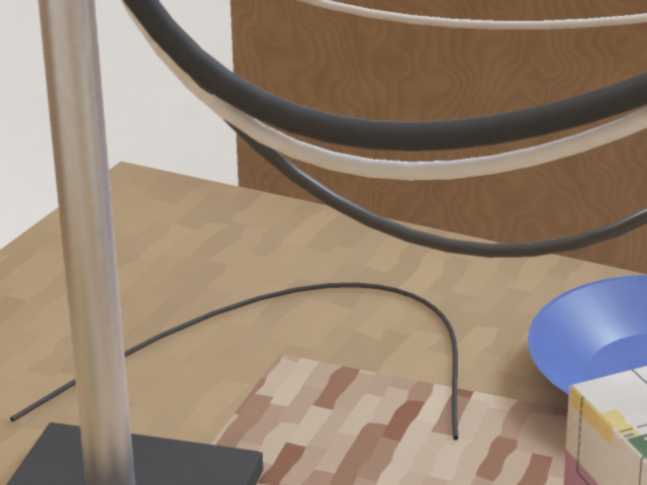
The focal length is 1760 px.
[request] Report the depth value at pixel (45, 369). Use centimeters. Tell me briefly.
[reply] Roughly 99.7 cm from the viewpoint.
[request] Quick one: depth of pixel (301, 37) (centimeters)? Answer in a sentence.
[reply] Pixel (301, 37) sits about 134 cm away.
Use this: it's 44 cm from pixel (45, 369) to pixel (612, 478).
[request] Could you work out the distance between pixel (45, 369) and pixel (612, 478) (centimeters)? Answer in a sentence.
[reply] No need to estimate: it's 44 cm.
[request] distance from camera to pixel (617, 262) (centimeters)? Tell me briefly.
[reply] 131 cm from the camera.
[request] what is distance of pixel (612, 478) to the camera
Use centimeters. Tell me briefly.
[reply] 65.4 cm.
